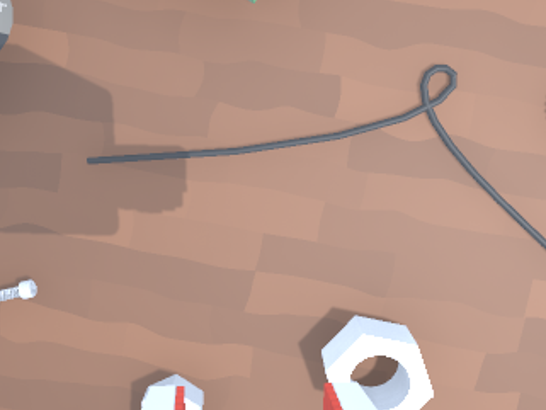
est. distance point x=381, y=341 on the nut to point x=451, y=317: 0.039 meters.
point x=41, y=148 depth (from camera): 0.241 meters.
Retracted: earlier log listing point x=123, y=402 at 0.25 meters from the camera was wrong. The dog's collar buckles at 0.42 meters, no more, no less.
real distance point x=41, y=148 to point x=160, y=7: 0.08 meters.
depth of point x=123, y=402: 0.263 meters.
